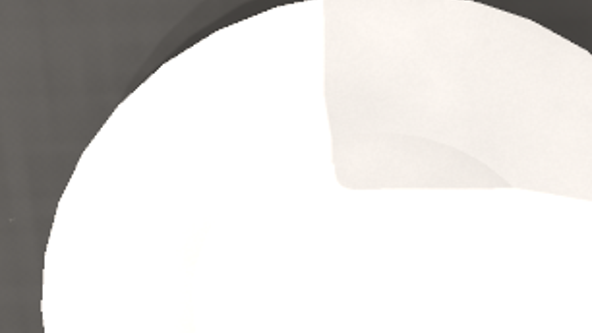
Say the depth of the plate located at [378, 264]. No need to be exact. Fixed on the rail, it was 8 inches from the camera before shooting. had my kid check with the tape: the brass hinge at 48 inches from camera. 8 inches.
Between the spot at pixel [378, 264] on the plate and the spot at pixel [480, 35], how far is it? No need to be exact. 2 inches.
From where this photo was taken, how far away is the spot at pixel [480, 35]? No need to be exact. 7 inches.
